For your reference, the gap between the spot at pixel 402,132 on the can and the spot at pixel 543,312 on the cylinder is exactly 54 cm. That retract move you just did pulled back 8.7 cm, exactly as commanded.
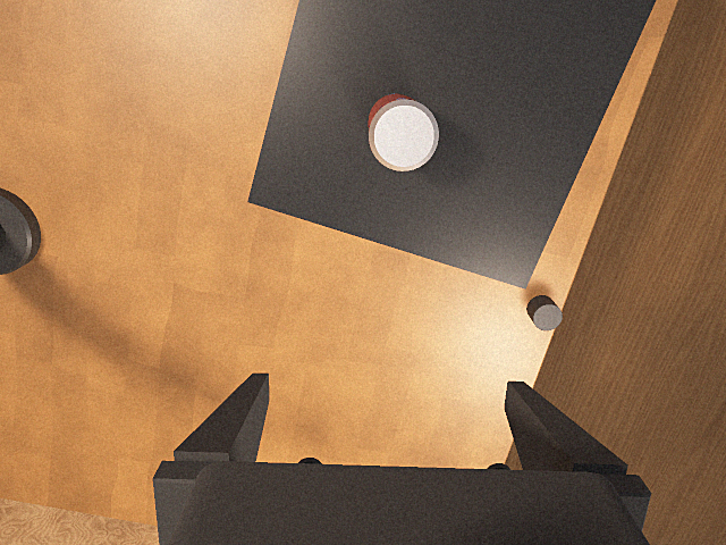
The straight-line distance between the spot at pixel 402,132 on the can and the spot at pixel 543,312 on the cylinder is 54 cm.
